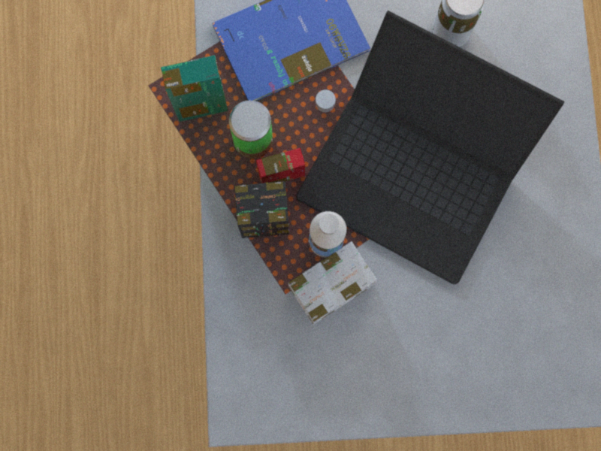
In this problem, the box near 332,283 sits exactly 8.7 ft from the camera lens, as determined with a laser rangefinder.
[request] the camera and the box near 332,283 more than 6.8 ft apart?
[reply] yep
